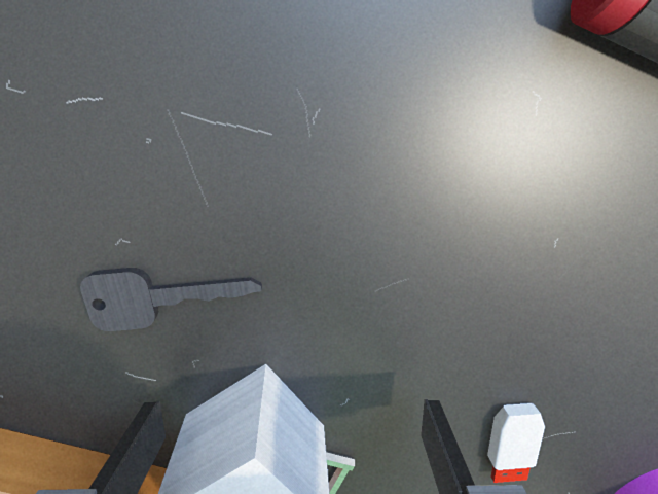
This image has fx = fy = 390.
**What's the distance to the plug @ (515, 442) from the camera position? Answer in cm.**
14.7 centimetres.

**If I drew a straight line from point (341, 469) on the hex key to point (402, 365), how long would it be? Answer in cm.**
5 centimetres.

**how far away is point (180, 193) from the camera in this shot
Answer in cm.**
11.2 centimetres.

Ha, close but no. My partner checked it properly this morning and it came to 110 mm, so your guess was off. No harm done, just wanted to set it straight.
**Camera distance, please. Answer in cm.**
11 centimetres.

